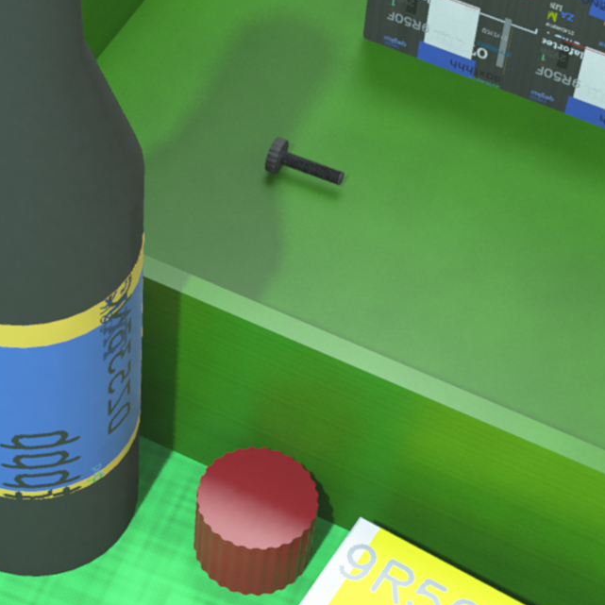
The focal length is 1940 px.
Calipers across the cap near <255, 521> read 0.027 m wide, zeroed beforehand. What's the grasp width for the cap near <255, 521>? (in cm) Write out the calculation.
Actual span = 2.7 cm, as given
So the width is 2.7 cm.
